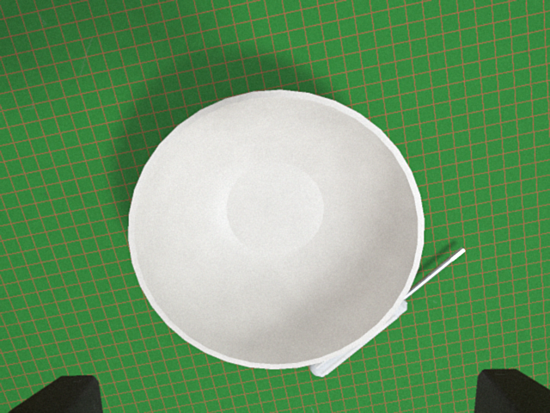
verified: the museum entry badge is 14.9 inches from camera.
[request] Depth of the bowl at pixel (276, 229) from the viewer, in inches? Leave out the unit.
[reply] 12.2
